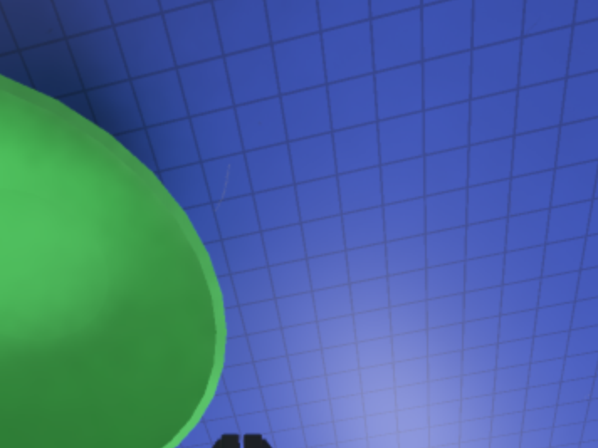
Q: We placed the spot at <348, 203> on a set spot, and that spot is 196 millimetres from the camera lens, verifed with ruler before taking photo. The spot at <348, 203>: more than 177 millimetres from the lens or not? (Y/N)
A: Y
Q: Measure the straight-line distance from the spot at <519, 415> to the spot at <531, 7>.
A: ~196 millimetres
